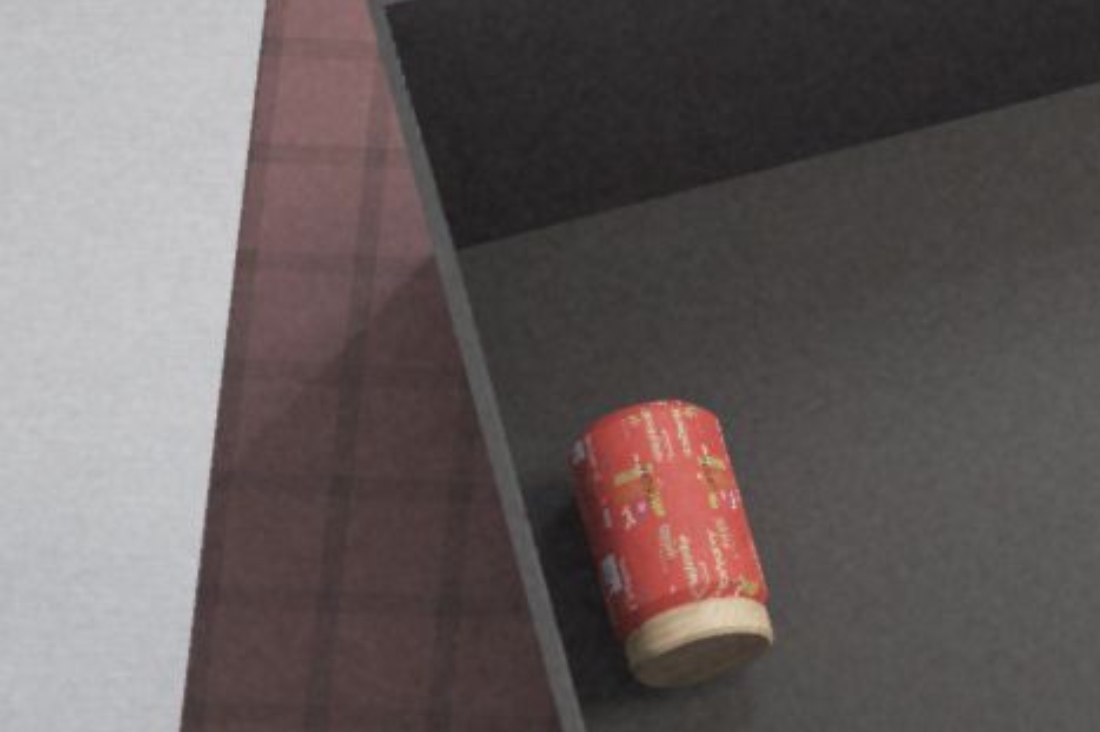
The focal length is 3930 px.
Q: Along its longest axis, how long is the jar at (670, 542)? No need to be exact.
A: around 0.1m
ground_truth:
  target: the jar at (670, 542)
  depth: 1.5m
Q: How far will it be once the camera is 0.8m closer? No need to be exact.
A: Going by the figure you gave, it's 0.7m.
